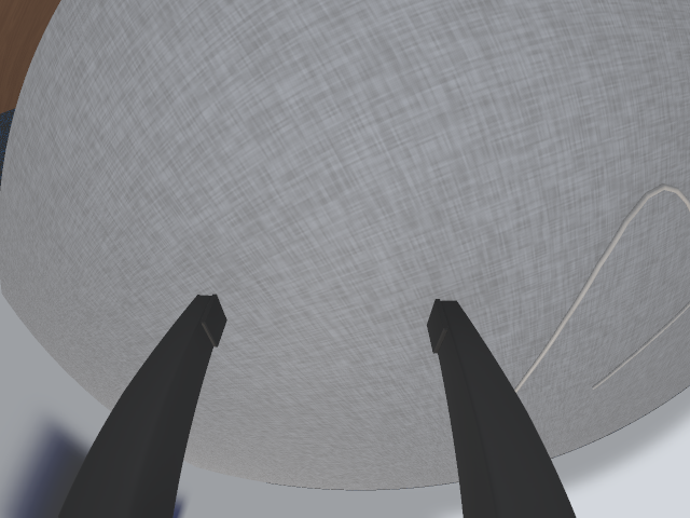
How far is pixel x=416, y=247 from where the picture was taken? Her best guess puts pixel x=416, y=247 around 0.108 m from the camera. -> Looks like 0.104 m.
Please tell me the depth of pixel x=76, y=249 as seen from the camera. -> Maybe 0.134 m.
